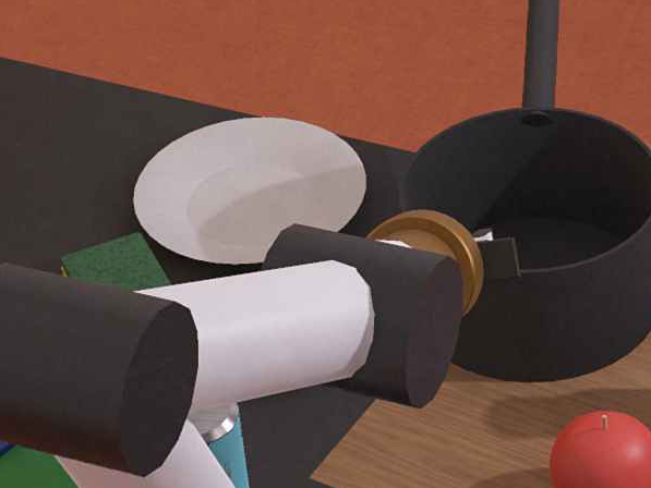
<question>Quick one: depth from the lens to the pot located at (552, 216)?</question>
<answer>2.05 m</answer>
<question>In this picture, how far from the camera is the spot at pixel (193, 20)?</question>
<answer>3.51 m</answer>
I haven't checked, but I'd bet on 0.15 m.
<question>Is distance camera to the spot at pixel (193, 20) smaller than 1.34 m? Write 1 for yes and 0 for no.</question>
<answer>0</answer>
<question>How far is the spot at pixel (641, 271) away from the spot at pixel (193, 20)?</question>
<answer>1.66 m</answer>
